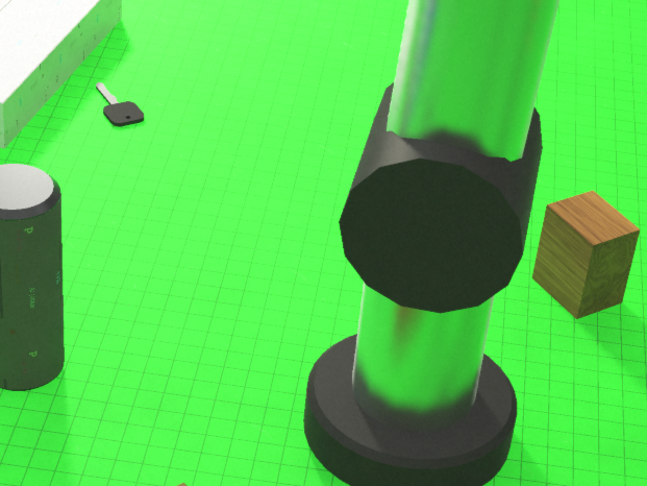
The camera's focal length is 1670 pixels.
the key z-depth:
1250 millimeters.
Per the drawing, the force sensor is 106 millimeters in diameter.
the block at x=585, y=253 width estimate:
64 millimeters.
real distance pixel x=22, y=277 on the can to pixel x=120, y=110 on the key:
332 millimeters.
